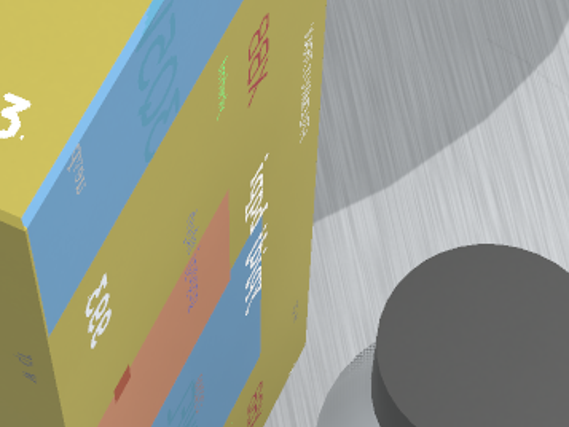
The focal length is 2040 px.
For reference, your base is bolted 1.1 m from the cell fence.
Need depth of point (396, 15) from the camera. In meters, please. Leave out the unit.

0.429

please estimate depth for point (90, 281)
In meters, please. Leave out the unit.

0.231

